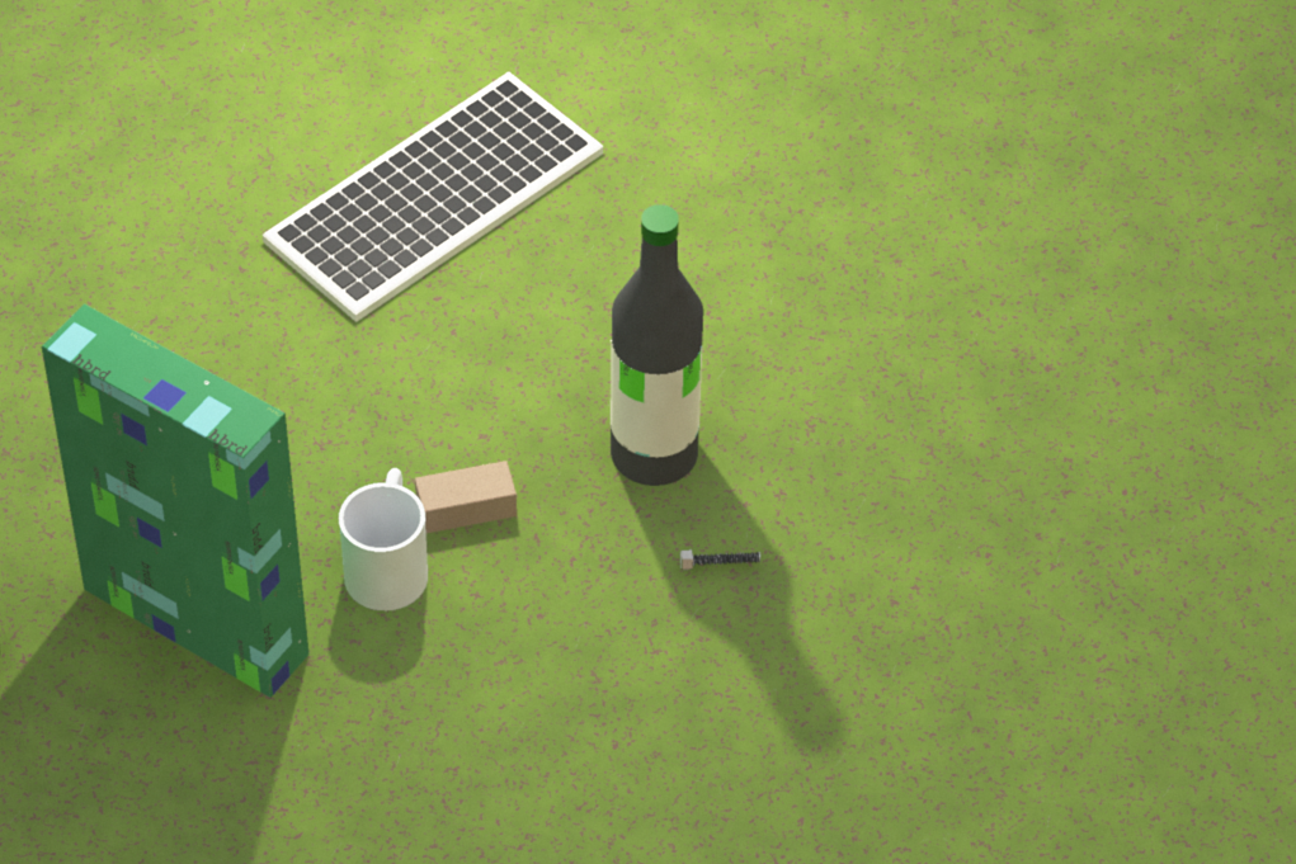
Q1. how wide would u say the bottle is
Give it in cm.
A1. 7 cm

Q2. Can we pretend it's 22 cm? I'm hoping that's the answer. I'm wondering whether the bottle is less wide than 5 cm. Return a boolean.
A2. false

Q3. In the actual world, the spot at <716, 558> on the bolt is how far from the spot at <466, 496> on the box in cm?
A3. 22 cm

